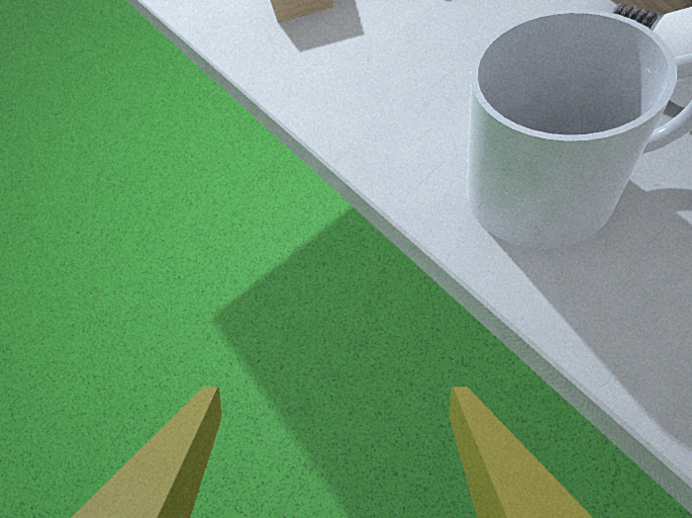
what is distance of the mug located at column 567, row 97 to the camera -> 25.6 cm
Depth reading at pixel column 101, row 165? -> 148.3 cm
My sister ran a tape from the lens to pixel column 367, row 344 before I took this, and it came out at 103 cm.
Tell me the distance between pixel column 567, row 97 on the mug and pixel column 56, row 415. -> 123.3 cm
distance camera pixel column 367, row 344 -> 103 cm
